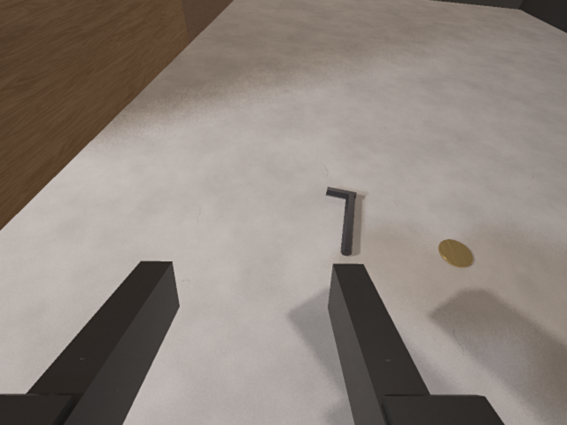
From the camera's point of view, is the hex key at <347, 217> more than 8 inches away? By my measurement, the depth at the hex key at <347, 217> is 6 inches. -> No.
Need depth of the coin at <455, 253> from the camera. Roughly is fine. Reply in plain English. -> 6 inches from the camera.
